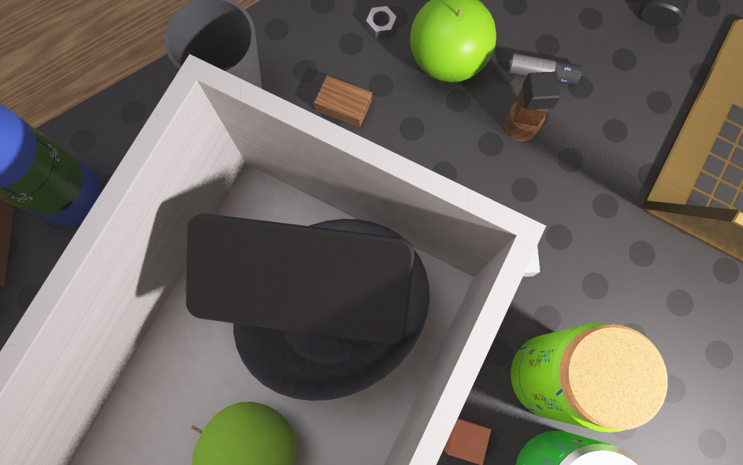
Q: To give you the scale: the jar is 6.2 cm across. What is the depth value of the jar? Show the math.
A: Physical span ~ 6.2 cm, as given
Endpoints: (577, 425), (602, 323)
Span in pixels = sqrt((602 - 577)**2 + (425 - 323)**2) = 105 px
Focal length ~ 620 px
Depth = focal length * physical span / span in pixels = 620 * 6.2 / 105 = 36.6 cm
